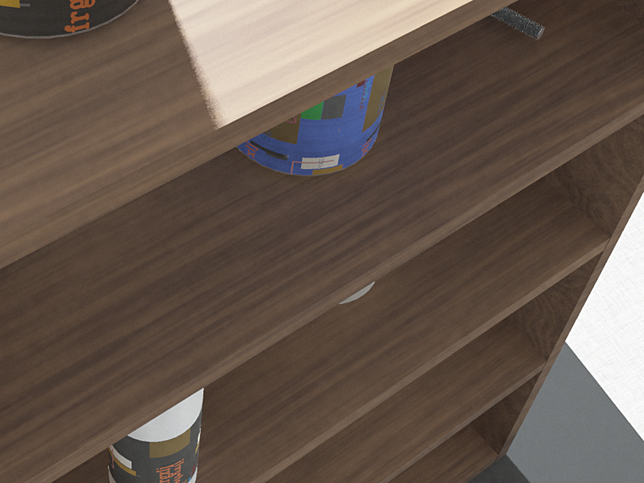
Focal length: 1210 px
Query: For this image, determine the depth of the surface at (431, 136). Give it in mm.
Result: ~569 mm
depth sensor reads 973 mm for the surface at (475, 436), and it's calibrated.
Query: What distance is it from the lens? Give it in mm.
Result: 973 mm
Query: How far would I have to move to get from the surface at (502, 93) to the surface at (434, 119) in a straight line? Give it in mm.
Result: ~41 mm
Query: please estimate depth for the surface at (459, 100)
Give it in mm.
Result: ~585 mm
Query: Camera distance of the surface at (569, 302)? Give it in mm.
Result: ~796 mm
